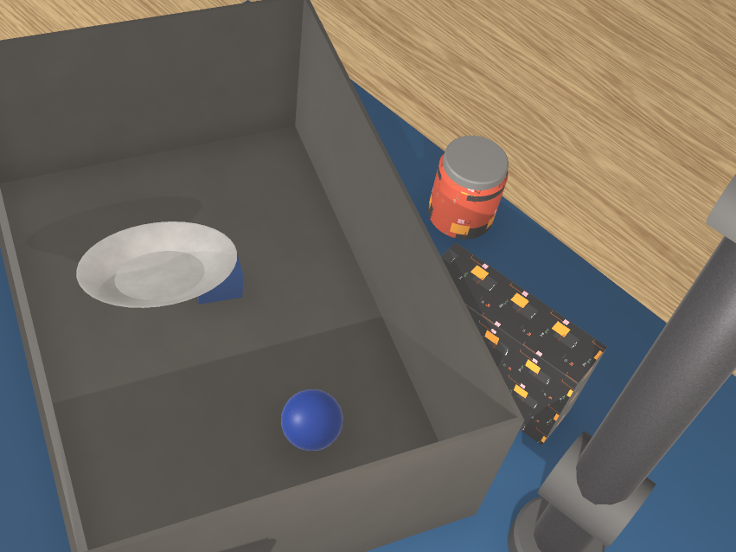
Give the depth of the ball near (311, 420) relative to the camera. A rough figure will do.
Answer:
41 in
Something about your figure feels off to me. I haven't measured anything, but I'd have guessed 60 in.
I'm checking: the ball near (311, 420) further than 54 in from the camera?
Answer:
No
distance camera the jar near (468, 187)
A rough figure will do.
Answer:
47 in
